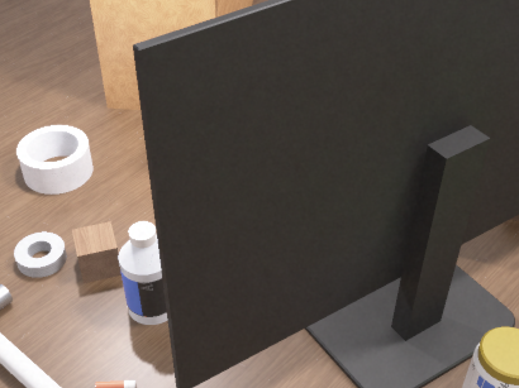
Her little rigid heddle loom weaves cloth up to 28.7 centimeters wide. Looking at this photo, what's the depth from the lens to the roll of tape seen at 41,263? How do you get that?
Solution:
Actual size ≈ 6.2 cm
Opposite edges: (16, 262), (63, 247)
Size in pixels = sqrt((63 - 16)^2 + (262 - 247)^2) = 49 px
Focal length ≈ 750 px
Distance = focal length * actual size / size in pixels = 750 * 6.2 / 49 = 94.9 cm
